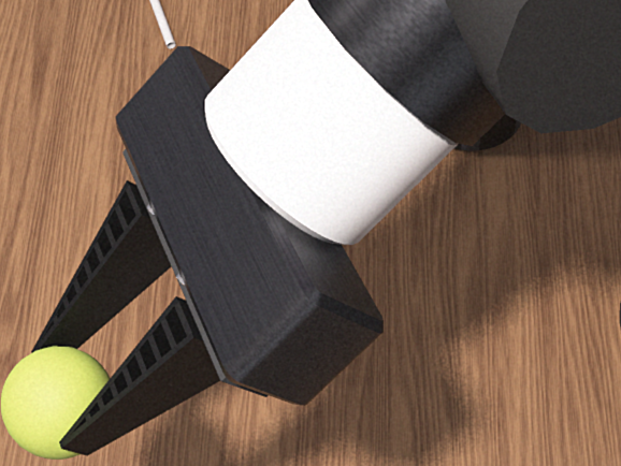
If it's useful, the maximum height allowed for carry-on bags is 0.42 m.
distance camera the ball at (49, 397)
0.444 m
